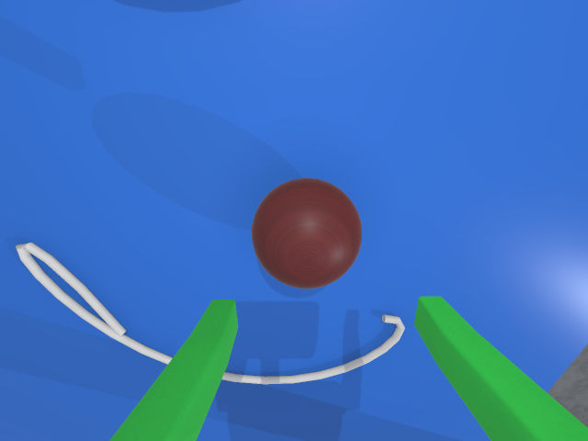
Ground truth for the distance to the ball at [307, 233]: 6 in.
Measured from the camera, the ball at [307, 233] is 6 in away.
